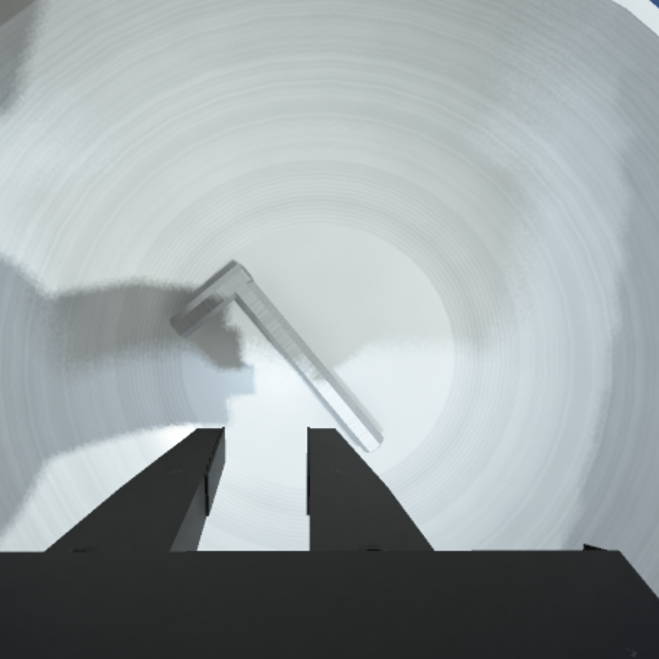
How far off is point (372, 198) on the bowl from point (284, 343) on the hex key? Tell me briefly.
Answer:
About 0.044 metres.
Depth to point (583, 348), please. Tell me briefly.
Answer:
Maybe 0.182 metres.
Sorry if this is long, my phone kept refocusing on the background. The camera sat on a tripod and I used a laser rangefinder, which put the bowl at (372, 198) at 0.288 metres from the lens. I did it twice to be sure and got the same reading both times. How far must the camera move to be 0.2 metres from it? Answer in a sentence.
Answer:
It works out to 0.088 metres.
